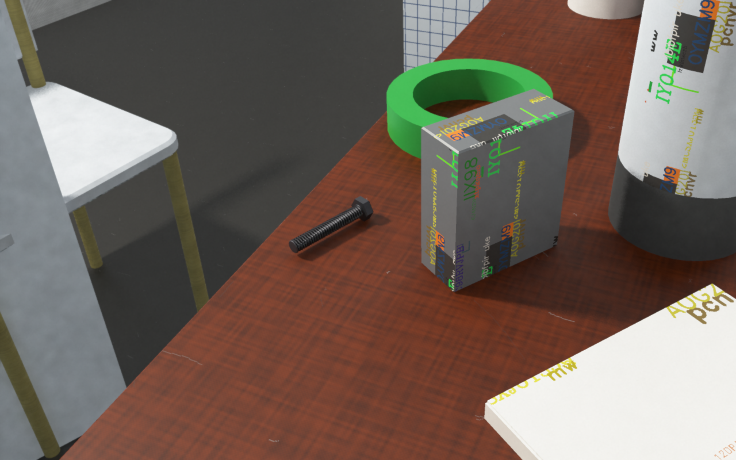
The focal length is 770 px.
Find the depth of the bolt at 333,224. ~433 mm.
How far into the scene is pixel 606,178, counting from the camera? ~475 mm.
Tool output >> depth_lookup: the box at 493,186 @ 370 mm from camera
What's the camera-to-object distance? 370 mm.
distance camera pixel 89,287 ~1268 mm.
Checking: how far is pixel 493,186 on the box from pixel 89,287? ~1043 mm.
